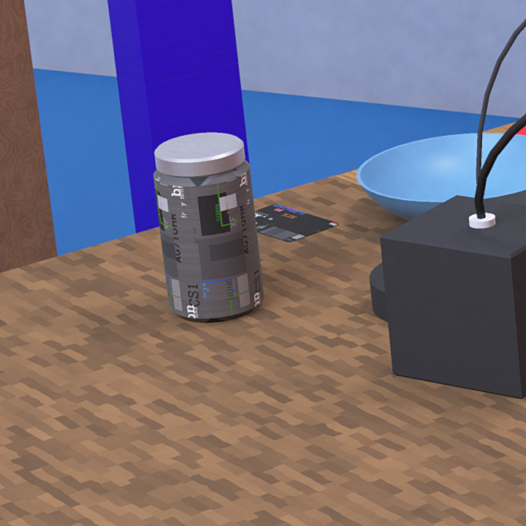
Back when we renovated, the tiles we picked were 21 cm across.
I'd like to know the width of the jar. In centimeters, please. 7 cm
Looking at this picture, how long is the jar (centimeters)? 14 cm
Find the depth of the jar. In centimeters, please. 245 cm
